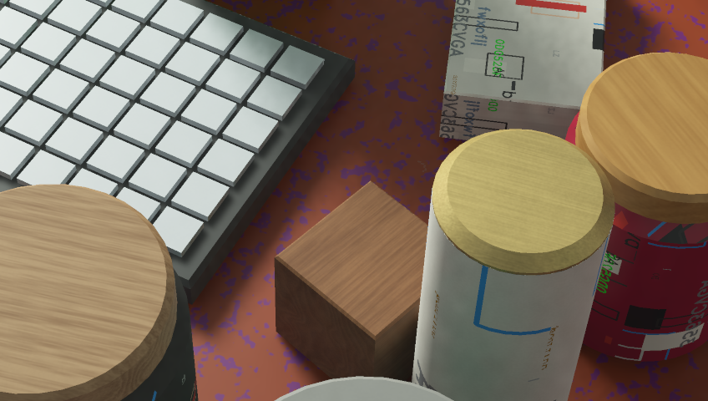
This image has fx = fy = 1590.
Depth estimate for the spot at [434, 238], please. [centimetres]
Looks like 46.1 centimetres.
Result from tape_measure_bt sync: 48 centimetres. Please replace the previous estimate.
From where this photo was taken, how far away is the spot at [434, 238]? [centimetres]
48 centimetres, as you mentioned.
